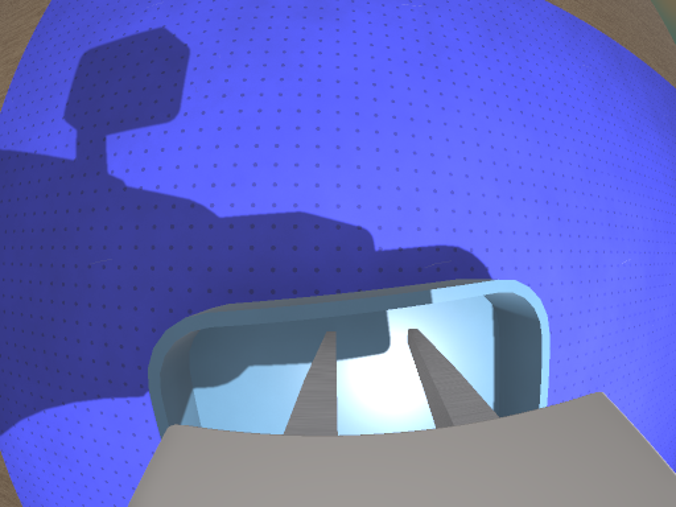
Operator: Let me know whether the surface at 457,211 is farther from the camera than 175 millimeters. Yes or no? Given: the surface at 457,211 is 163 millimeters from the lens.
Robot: No.
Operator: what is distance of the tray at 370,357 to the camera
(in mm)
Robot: 149 millimeters.
